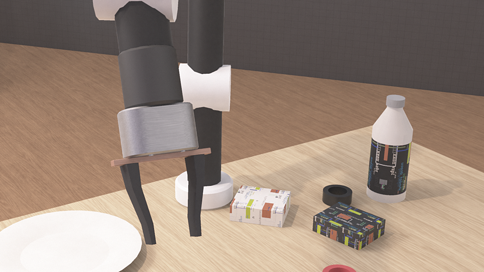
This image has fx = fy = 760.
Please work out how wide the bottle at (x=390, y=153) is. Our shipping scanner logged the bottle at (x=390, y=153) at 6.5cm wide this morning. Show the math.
Physical span ≈ 6.5 cm (from the question)
So the width is 6.5 cm.
